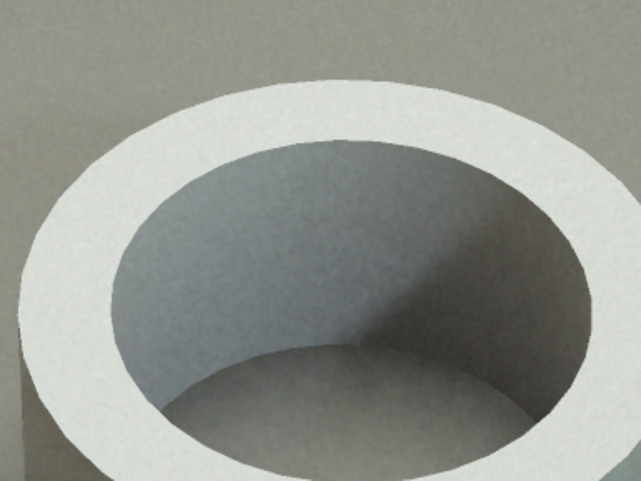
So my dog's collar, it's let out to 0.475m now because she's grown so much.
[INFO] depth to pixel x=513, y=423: 0.776m.
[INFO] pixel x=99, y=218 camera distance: 0.74m.
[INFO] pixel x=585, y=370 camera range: 0.718m.
